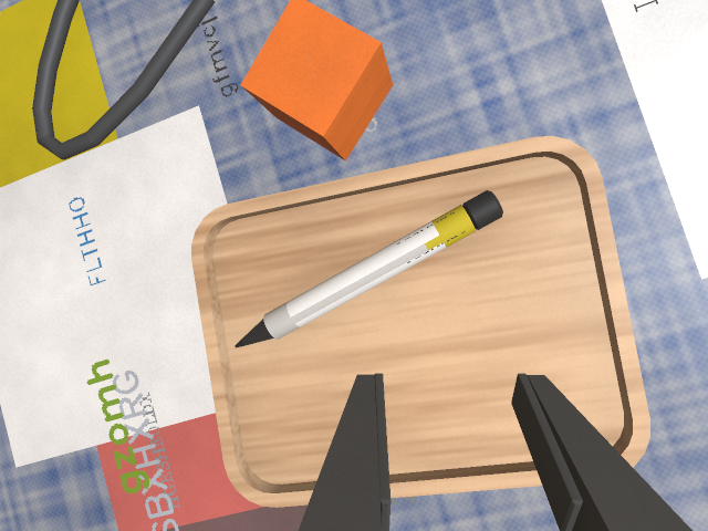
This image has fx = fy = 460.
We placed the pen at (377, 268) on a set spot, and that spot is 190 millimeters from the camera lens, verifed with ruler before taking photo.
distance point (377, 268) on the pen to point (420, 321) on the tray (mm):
31
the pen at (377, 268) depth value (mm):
190
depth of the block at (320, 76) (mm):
172
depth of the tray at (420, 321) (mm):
199
